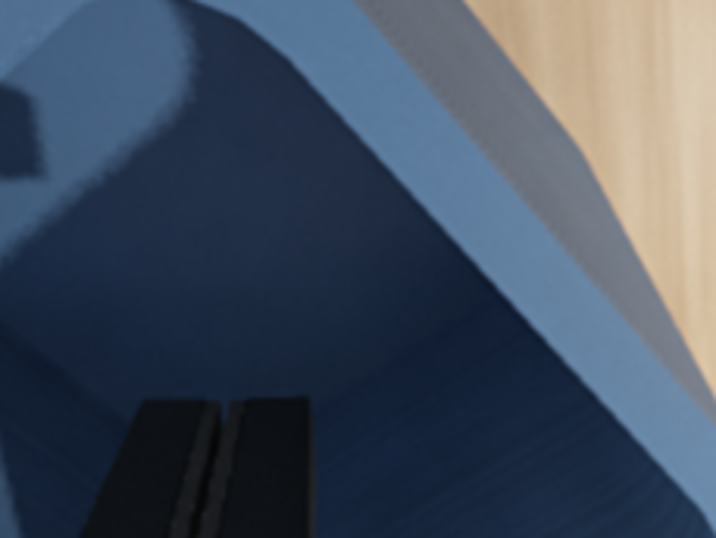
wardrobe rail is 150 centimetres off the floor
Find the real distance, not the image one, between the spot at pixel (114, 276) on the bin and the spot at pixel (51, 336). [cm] Approximately 1.8 centimetres.
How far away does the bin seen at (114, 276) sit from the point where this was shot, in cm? Approximately 14.7 centimetres.
